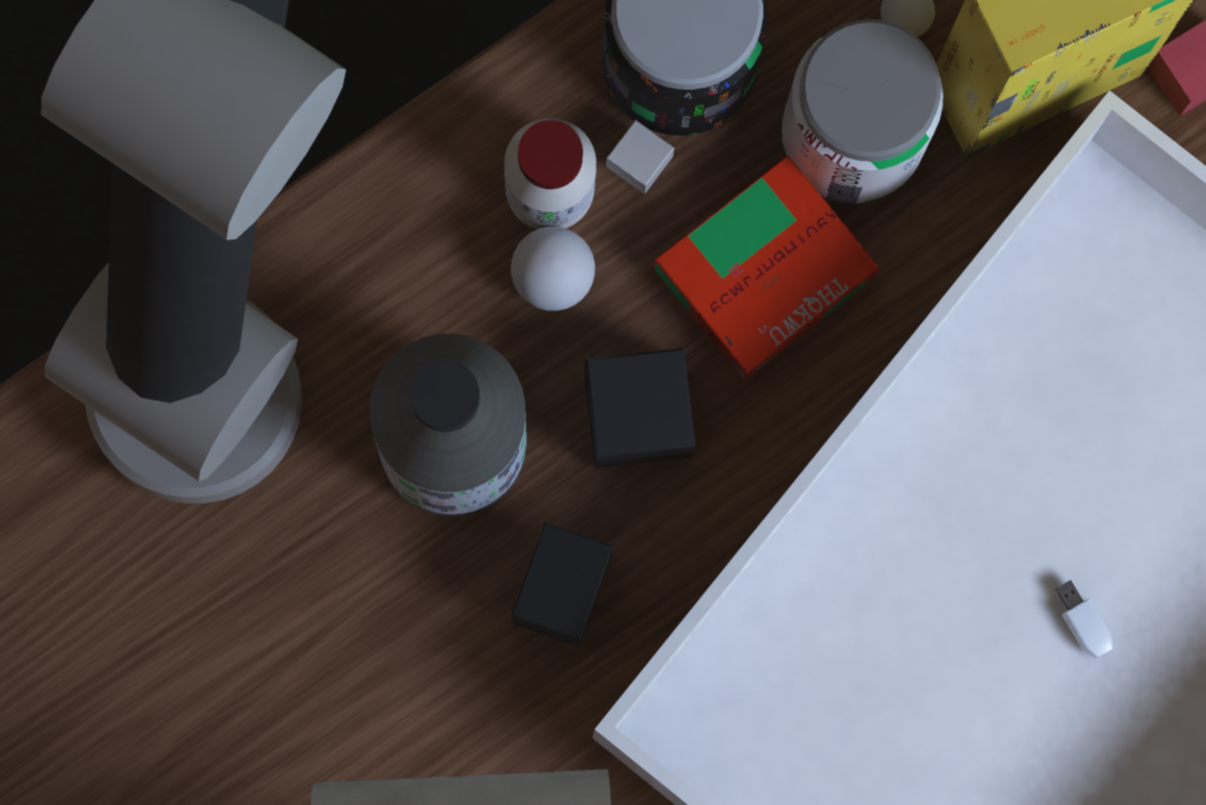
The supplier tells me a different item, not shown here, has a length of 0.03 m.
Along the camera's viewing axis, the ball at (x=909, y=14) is 1.96 m out.
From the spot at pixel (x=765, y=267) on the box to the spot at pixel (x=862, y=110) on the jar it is 0.11 m.
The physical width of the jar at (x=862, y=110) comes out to 0.07 m.
